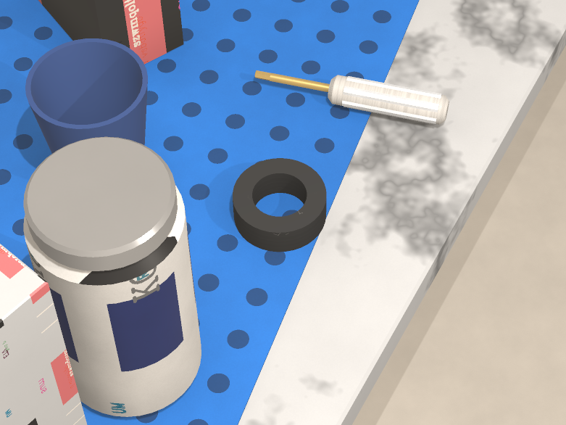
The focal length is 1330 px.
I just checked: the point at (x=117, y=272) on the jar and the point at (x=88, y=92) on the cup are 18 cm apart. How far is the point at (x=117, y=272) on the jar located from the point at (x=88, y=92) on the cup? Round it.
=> 18 cm.
